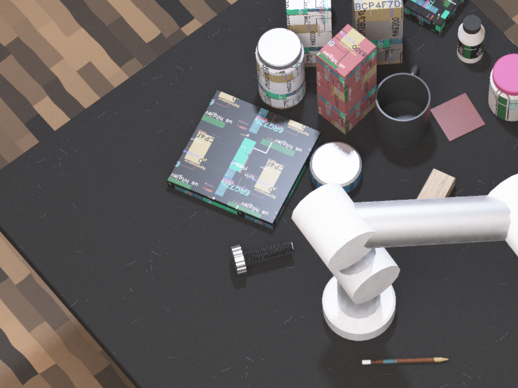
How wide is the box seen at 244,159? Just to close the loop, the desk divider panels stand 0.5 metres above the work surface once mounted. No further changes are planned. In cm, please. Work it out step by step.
Depth ≈ 407.7 cm
Edges: (191, 137), (297, 181)
Size in the image = √((297 - 191)² + (181 - 137)²) = 115 px
Focal length ≈ 2490 px
True size = depth × size in the image / focal length = 407.7 × 115 / 2490 = 18.8 cm
